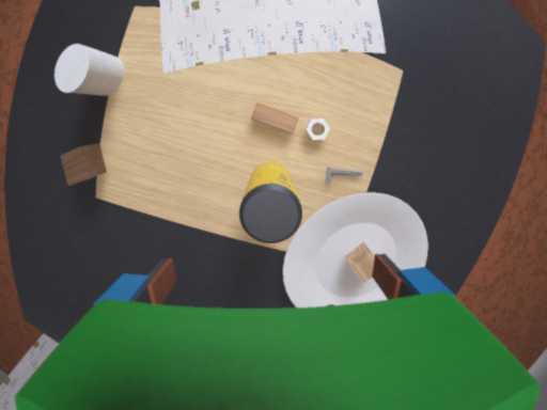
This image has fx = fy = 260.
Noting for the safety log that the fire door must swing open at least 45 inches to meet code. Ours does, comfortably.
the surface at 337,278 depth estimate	15.1 inches
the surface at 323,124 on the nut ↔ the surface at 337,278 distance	8.9 inches
